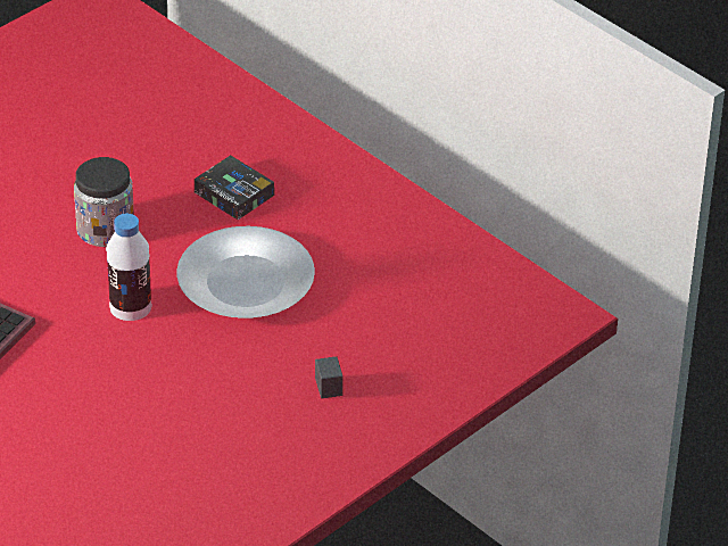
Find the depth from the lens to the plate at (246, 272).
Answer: Approximately 364 centimeters.
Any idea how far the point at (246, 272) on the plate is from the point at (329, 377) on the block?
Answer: Approximately 25 centimeters.
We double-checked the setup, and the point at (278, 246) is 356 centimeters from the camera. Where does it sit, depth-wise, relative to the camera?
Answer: 356 centimeters.
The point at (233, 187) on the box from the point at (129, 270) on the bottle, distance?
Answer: Approximately 26 centimeters.
